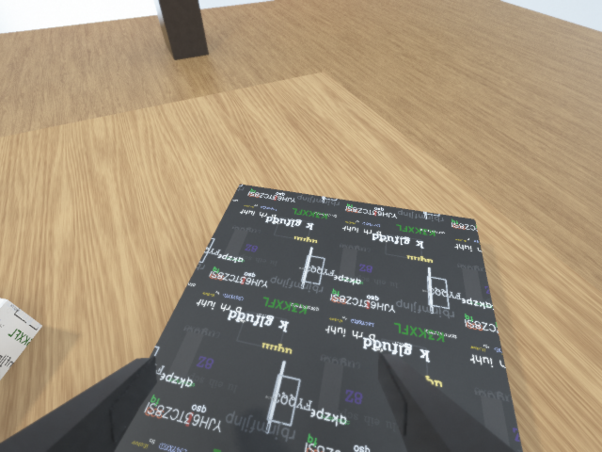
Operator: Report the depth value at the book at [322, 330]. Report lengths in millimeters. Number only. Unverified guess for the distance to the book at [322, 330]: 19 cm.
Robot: 166
